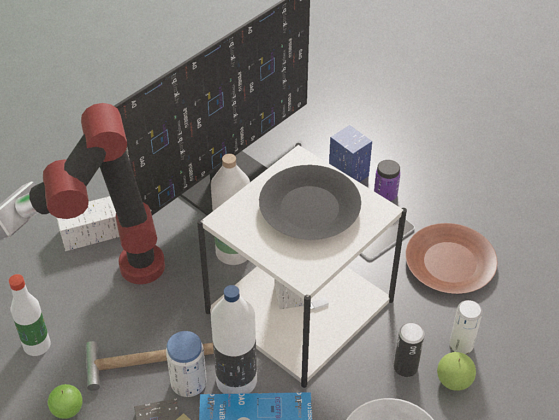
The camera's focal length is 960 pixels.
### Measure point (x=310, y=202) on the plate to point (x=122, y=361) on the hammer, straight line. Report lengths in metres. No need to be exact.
Close to 0.5 m.

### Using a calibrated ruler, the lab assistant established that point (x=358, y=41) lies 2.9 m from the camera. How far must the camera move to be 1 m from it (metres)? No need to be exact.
It works out to 1.9 m.

